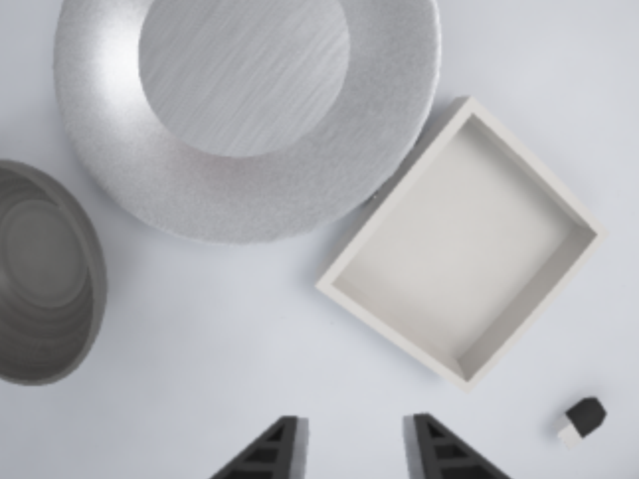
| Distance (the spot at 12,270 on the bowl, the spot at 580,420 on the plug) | 12.4 in |
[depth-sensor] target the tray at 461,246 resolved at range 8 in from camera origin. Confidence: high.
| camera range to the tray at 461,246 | 8 in |
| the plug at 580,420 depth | 8.4 in |
